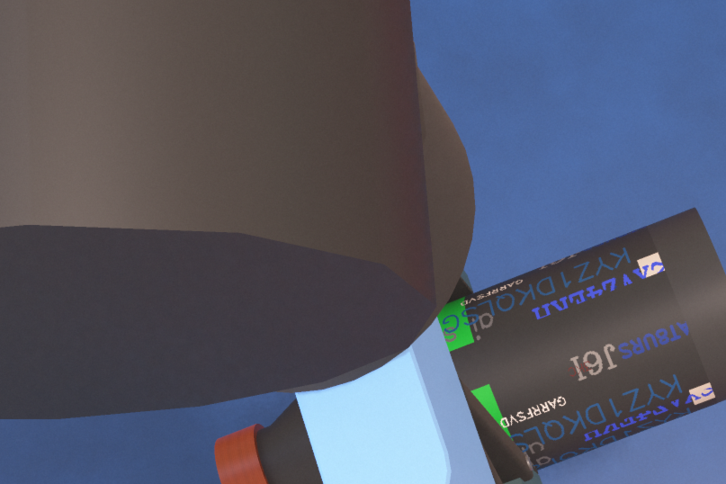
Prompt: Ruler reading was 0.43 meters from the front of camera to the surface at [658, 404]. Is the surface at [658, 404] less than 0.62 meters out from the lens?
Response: Yep.

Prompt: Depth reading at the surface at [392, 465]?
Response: 0.29 meters.

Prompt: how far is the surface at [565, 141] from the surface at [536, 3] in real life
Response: 0.06 meters.

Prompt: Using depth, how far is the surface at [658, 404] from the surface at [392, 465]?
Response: 0.16 meters.

